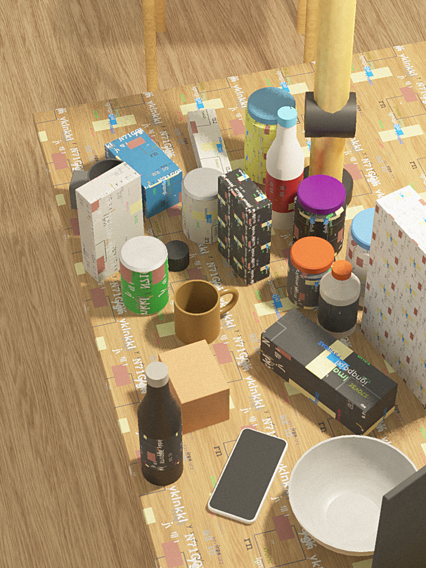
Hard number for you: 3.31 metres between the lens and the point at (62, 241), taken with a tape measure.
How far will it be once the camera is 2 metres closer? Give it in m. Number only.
1.31
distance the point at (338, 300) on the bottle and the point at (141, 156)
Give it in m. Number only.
0.44
